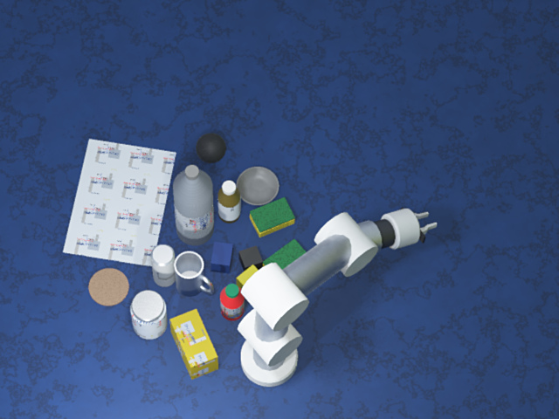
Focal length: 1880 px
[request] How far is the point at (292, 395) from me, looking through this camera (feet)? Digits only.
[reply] 13.8
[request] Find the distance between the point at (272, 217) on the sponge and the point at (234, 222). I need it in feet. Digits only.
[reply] 0.3
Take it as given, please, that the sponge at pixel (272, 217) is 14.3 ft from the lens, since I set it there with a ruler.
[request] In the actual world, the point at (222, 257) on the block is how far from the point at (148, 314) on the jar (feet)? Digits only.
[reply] 0.8
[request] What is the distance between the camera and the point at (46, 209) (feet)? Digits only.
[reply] 14.4
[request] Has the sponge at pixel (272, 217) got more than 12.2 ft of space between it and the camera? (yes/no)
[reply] Yes.
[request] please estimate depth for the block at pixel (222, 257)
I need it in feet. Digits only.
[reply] 14.1
